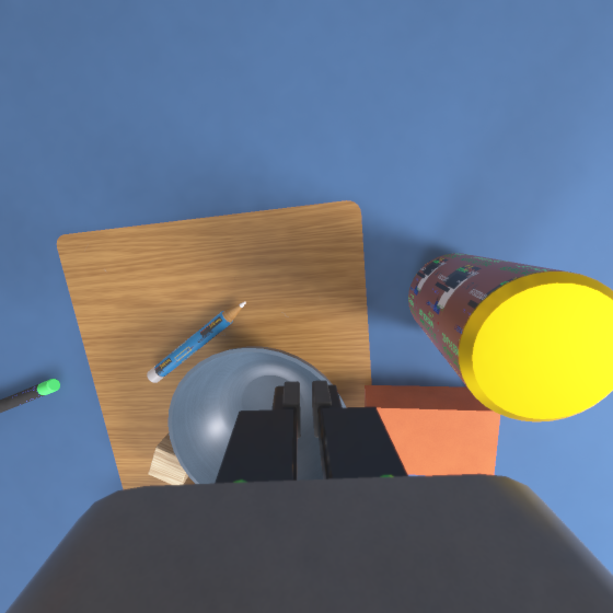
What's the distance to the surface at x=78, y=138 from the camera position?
Approximately 25.1 centimetres

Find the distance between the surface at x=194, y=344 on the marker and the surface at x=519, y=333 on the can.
Approximately 23.1 centimetres

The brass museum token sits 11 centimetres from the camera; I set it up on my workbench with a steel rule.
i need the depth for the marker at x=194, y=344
Approximately 26.4 centimetres

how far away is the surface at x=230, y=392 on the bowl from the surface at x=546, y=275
Approximately 24.5 centimetres

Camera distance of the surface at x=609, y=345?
Approximately 11.9 centimetres

